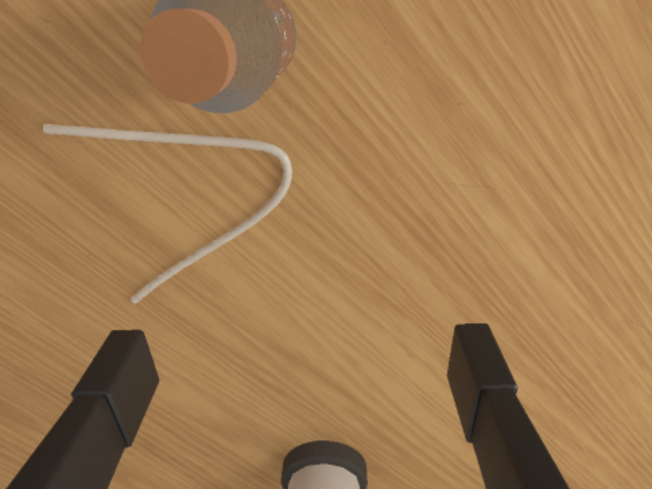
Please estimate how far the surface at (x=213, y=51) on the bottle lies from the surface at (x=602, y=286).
33.6 centimeters.

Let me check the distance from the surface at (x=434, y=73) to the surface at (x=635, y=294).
24.4 centimeters.

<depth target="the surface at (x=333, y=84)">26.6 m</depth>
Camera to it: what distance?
About 26.6 centimeters, going by the photo. Is 26.6 m a typo?

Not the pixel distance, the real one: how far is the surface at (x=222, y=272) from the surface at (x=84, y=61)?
17.1 centimeters.

